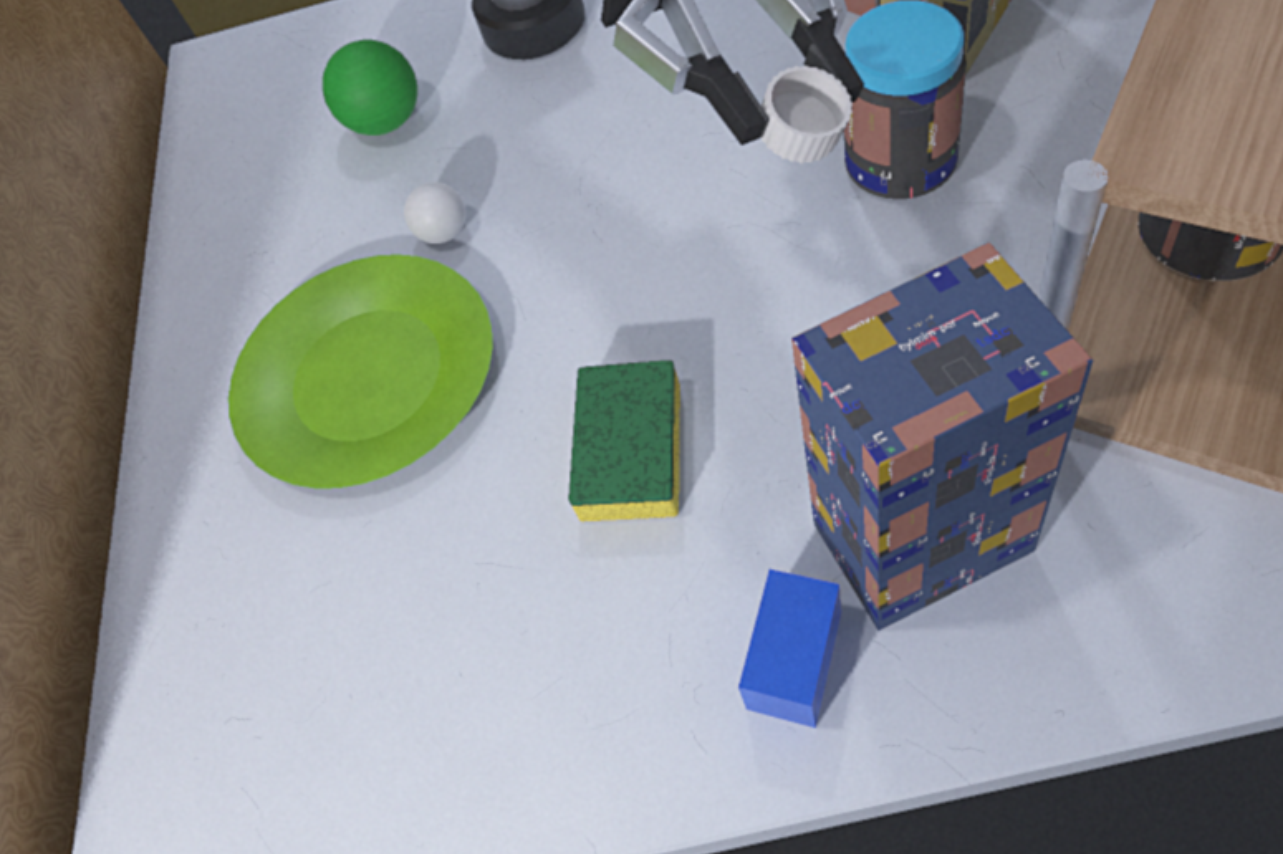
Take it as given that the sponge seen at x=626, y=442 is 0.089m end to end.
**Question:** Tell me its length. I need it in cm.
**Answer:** 8.9 centimeters

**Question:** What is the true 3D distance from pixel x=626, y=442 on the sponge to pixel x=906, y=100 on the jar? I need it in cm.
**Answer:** approximately 24.4 centimeters

